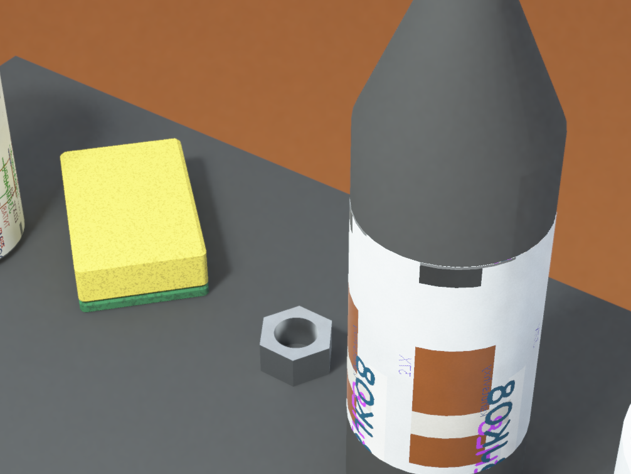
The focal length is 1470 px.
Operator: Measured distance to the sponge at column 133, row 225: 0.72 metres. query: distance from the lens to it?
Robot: Using the given value, 0.72 metres.
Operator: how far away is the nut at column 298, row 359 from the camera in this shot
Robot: That's 0.665 metres.
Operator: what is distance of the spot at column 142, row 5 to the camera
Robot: 2.614 metres.
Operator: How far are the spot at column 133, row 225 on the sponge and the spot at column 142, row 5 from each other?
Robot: Straight line: 1.949 metres.
